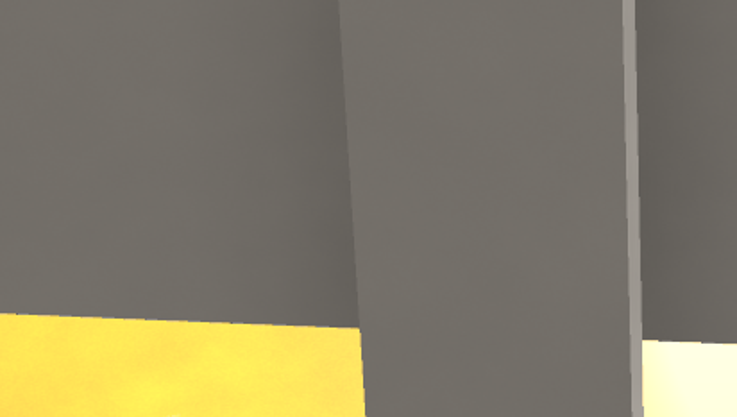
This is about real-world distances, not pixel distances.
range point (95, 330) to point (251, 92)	27.1 centimetres
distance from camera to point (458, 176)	102.9 centimetres
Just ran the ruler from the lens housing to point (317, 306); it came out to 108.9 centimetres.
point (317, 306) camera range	108.9 centimetres
